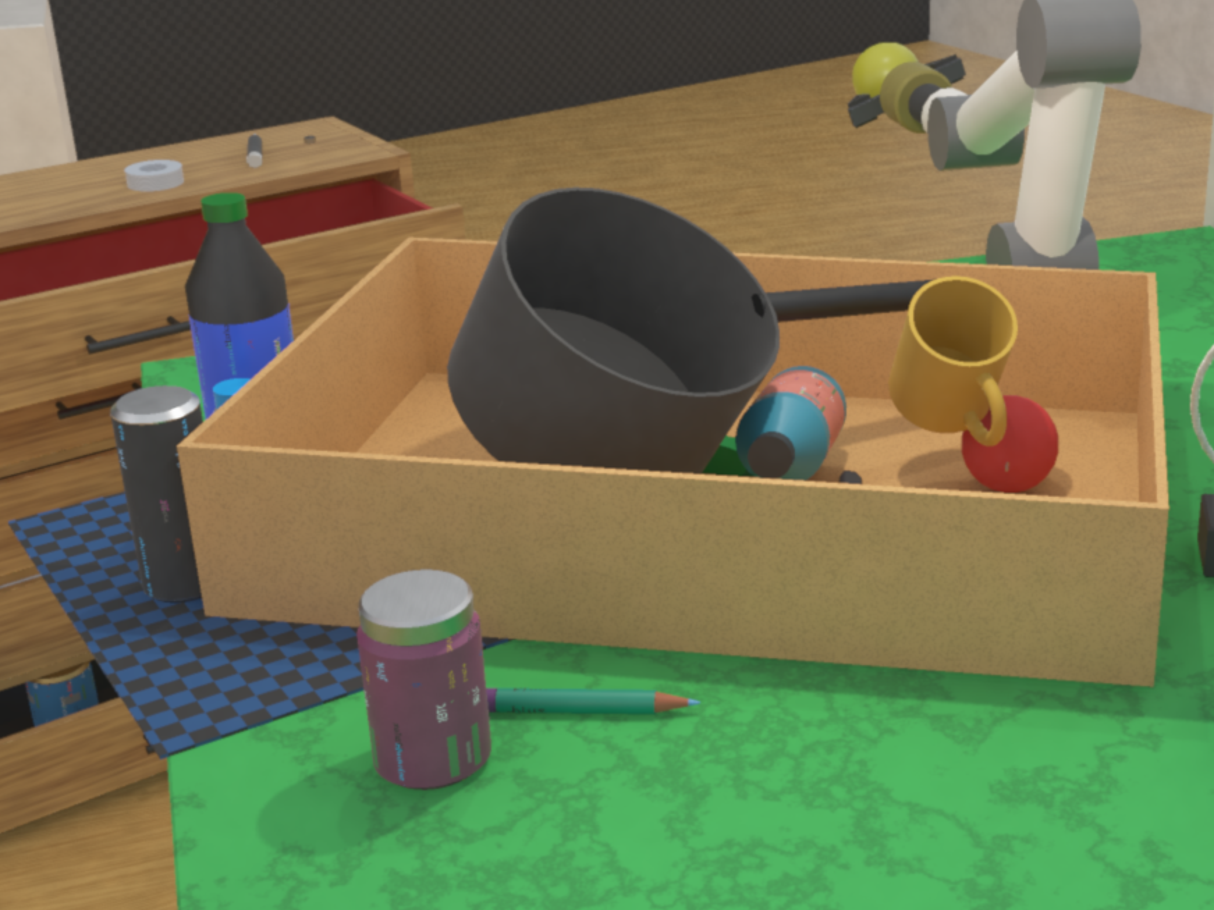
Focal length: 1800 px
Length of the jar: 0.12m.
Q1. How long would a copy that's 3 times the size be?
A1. 0.36m

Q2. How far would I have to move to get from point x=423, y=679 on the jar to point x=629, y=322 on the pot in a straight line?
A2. 0.442m

